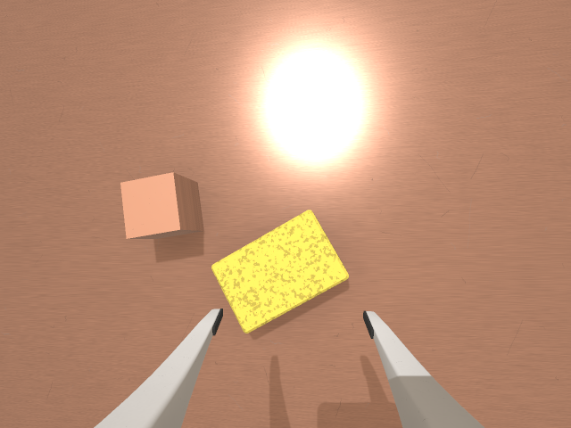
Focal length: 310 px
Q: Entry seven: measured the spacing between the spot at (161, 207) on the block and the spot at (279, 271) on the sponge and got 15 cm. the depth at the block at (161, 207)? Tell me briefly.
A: Depth: 34.7 cm.
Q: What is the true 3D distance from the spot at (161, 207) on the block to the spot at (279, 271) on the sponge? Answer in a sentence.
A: I get 15 cm.
